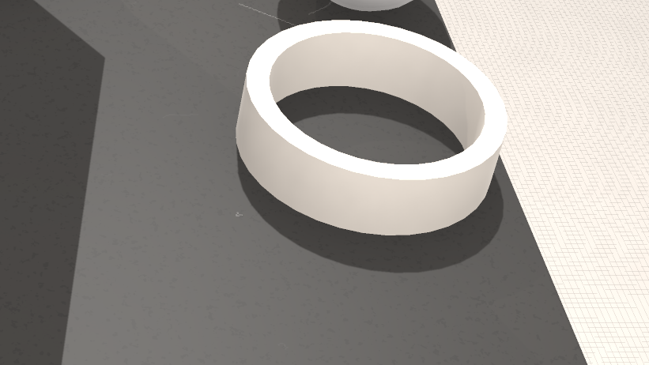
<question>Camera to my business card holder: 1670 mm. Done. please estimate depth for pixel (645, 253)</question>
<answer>2072 mm</answer>
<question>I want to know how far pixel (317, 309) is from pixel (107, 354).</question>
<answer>70 mm</answer>
